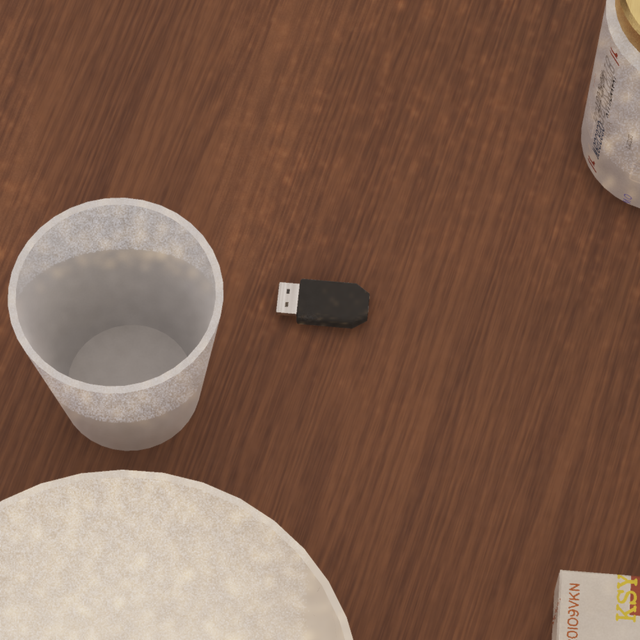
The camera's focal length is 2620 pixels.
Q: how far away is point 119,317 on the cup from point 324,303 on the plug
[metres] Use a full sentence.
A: Going straight from point 324,303 on the plug to point 119,317 on the cup covers 0.087 meters.
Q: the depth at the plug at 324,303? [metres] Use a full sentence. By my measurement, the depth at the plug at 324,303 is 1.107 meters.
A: Along the camera's viewing axis, the plug at 324,303 is 1.107 meters out.
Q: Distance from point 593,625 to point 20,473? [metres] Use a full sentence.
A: Point 20,473 and point 593,625 are 0.245 meters apart.
